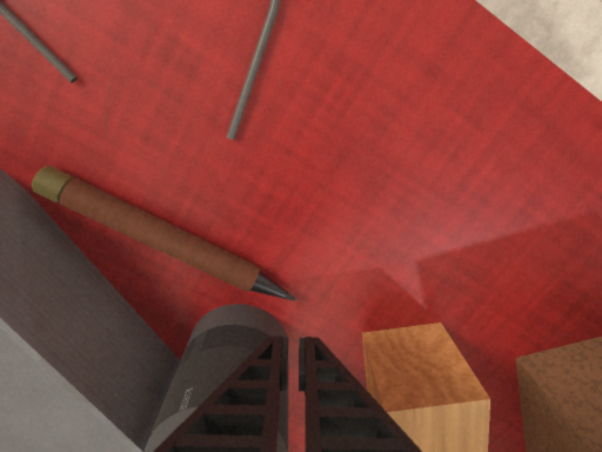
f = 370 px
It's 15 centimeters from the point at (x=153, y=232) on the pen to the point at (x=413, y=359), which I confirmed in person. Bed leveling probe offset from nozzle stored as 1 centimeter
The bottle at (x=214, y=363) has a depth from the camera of 17 centimeters.
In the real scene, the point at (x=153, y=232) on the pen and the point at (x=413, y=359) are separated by 15 centimeters, point to point.
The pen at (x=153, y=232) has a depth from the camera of 18 centimeters.
